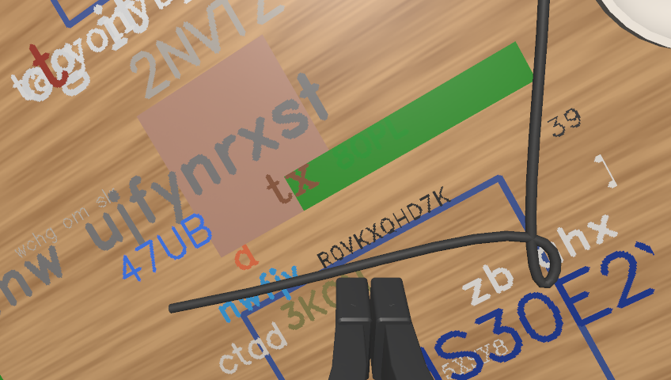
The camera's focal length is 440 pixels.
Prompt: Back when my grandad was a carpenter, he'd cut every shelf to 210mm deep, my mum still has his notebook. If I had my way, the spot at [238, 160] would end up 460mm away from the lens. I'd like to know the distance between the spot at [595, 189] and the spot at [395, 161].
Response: 91mm

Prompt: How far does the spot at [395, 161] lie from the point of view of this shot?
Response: 209mm

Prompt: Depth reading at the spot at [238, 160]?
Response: 218mm

